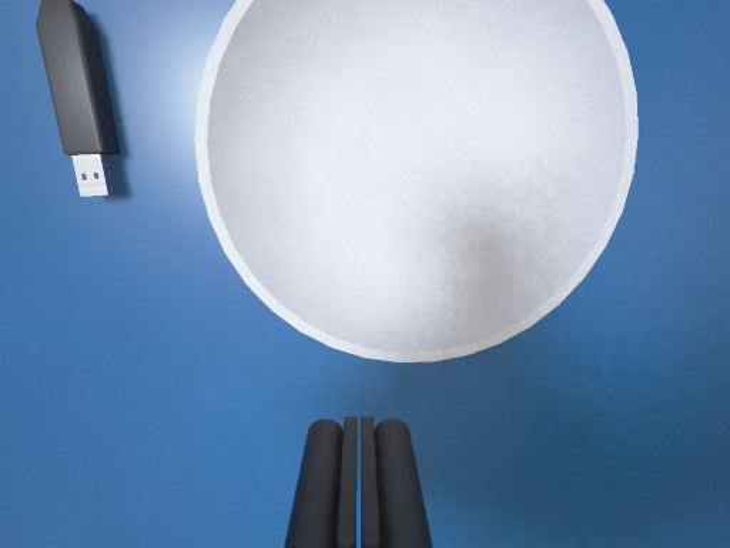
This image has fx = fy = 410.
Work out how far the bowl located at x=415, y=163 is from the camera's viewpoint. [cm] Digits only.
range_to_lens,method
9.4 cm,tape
9.4

